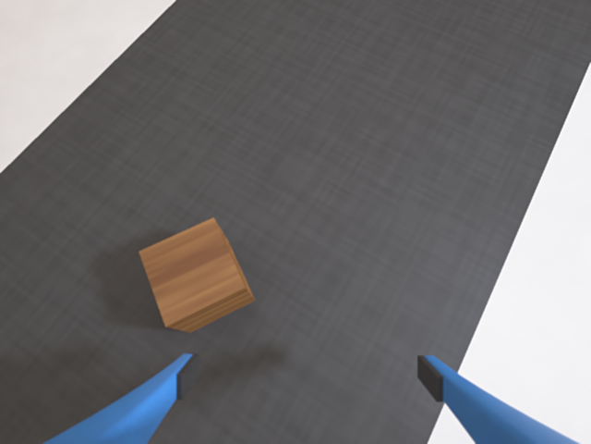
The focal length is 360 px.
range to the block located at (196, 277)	180 millimeters
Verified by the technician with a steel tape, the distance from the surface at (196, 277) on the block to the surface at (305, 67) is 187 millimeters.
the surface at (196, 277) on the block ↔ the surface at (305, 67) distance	187 millimeters
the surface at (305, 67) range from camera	280 millimeters
